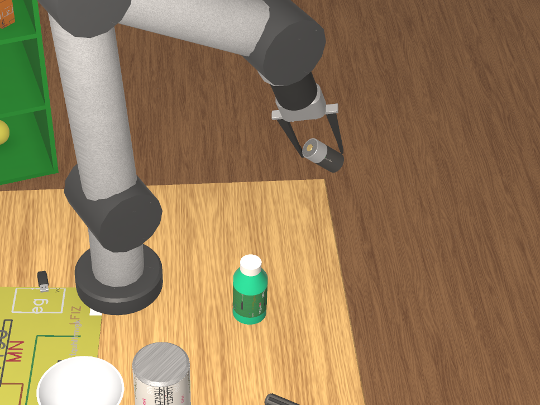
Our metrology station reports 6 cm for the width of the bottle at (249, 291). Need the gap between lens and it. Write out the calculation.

True size = 6.0 cm (as stated)
Edge pixels: (233, 289), (267, 289)
Apparent size = 267 − 233 = 34 px
Focal length ≈ 1190 px
Distance from the camera = focal length × true size ÷ apparent size = 1190 × 6.0 ÷ 34 = 210.0 cm
